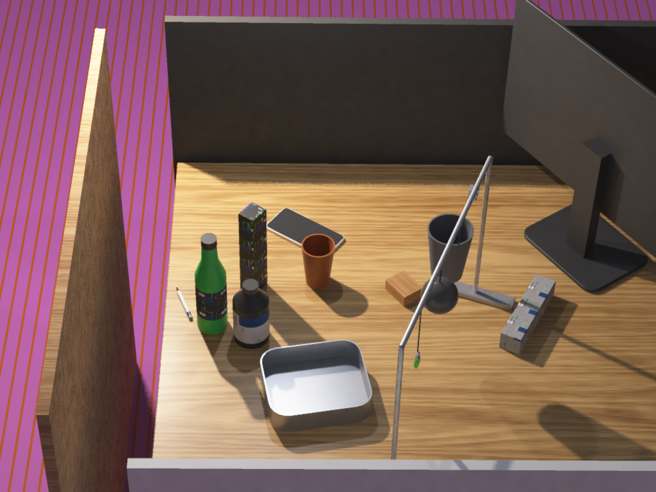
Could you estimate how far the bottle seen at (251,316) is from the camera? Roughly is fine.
3.1 m
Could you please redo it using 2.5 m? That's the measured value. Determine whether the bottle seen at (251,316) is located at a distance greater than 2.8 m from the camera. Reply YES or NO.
NO
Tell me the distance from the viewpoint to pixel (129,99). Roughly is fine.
3.8 m
